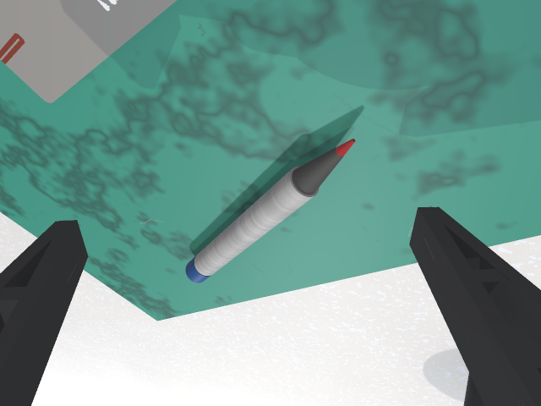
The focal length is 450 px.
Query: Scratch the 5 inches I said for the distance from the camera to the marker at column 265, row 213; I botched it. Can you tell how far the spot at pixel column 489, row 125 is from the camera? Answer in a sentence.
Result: It's roughly 5 inches from the lens.
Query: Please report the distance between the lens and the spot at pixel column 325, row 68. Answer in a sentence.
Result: I'd say 5 inches.
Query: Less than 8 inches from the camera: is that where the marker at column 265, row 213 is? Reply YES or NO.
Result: YES.
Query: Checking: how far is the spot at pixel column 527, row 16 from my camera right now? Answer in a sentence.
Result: That's 4 inches.
